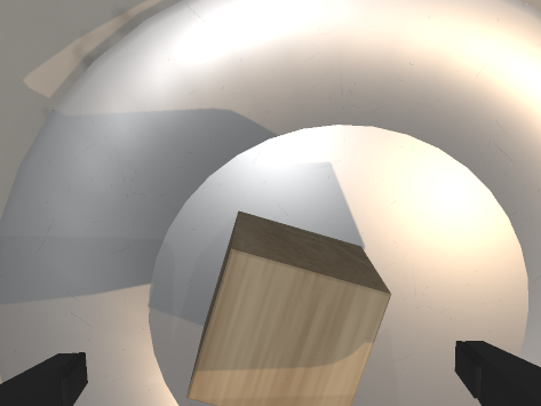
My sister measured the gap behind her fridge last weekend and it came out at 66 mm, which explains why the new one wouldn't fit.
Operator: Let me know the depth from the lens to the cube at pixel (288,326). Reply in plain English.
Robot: Its depth is about 148 mm.
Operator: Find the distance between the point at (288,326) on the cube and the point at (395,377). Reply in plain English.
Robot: Straight line: 78 mm.
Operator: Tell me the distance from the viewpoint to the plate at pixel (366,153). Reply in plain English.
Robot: Estimated at 185 mm.
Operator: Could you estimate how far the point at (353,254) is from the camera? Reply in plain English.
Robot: Close to 177 mm.
